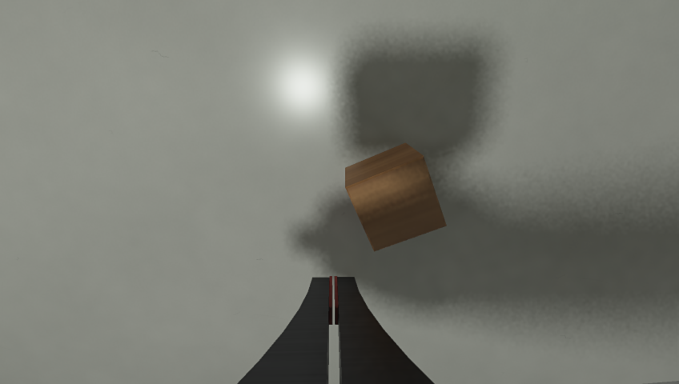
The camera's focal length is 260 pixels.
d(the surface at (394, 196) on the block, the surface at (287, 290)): 0.094 m
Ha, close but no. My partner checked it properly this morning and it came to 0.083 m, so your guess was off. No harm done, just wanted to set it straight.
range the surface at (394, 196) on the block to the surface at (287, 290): 0.083 m
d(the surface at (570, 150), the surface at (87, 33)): 0.196 m
